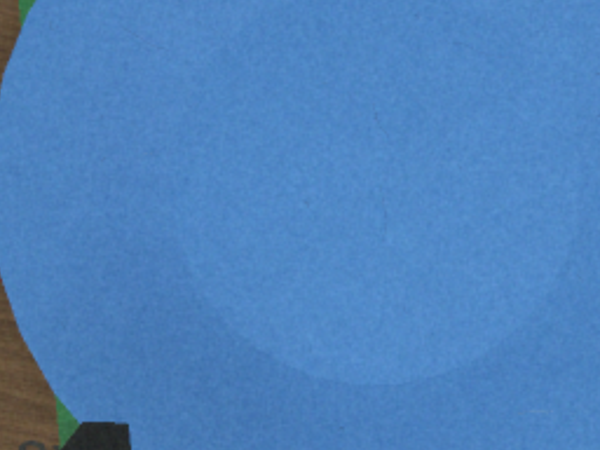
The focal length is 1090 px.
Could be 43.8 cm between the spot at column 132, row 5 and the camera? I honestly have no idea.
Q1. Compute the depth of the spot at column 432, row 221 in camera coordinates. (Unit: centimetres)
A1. 34

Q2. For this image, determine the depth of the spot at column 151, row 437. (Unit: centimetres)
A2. 32.7

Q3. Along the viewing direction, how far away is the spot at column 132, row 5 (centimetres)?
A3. 34.8

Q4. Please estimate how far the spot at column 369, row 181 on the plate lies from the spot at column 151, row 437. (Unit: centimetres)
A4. 10

